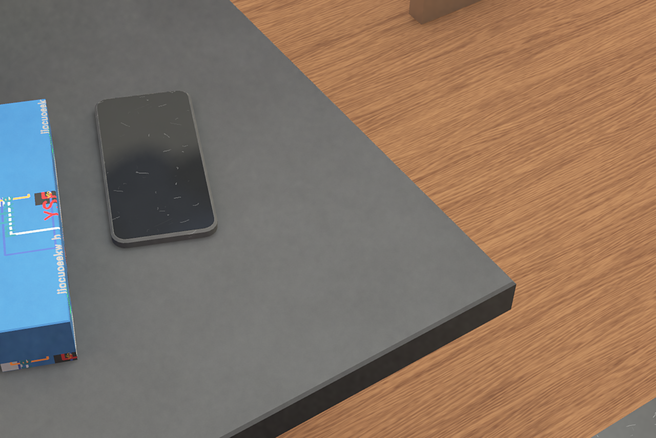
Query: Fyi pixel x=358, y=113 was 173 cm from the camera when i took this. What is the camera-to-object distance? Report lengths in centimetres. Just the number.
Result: 173
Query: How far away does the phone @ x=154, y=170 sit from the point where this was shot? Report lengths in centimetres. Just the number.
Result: 71
